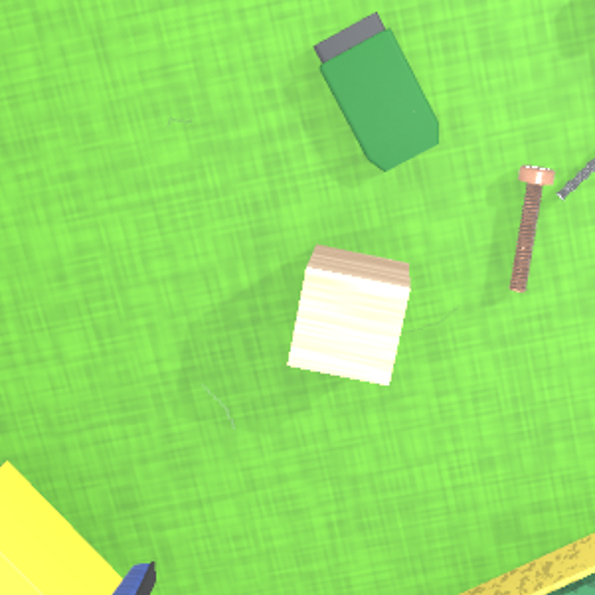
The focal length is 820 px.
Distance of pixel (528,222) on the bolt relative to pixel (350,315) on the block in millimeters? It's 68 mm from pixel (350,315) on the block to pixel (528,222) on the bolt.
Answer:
68 mm
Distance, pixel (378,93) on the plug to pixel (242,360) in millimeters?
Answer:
107 mm
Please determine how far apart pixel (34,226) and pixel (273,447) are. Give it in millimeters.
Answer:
116 mm
